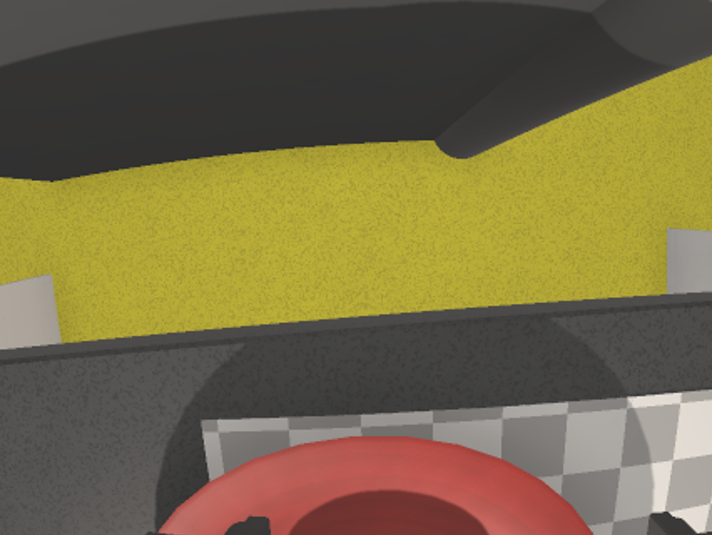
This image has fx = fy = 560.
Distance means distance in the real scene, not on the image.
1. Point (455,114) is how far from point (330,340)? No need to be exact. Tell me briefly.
About 0.46 metres, straight-line.
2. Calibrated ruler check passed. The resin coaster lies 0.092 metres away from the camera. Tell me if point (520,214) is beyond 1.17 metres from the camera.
no
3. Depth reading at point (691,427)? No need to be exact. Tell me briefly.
0.22 metres.
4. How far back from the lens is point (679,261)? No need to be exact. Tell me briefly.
Around 0.82 metres.
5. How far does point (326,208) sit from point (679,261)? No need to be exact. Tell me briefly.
Approximately 0.57 metres.
